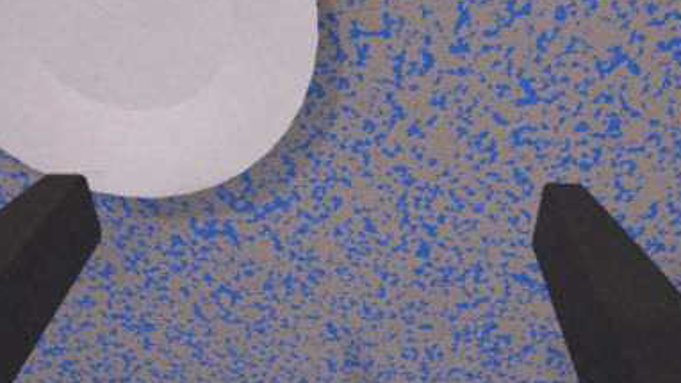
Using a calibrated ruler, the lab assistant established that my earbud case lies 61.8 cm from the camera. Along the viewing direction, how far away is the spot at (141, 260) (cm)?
26.5
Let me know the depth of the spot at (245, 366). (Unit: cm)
29.8
